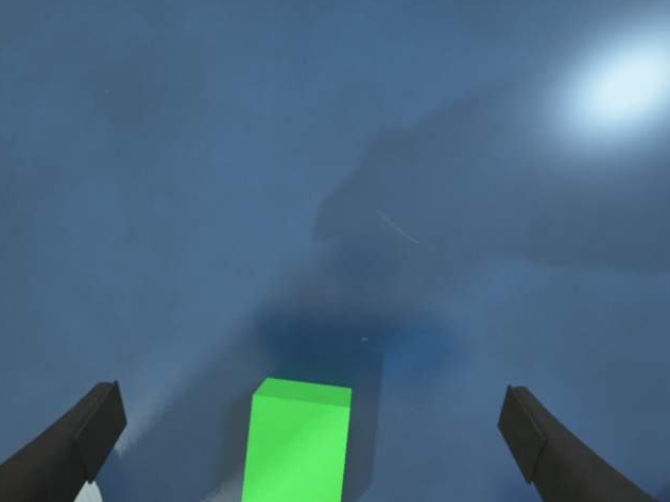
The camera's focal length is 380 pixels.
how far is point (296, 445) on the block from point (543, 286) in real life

120 mm.

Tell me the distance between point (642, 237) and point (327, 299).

135 mm.

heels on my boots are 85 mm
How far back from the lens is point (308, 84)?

172 mm.

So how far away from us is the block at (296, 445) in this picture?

146 mm.

